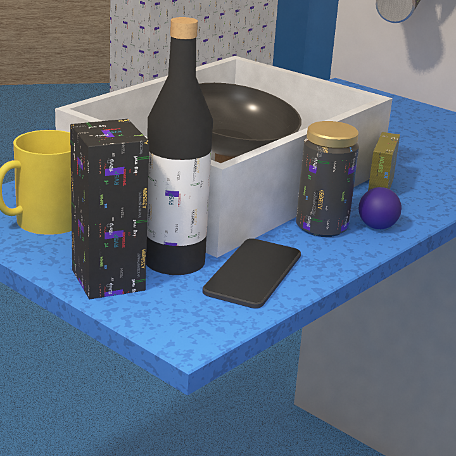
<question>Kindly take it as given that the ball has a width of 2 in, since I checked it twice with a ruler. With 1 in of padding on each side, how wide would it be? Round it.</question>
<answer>That would be 4 in.</answer>
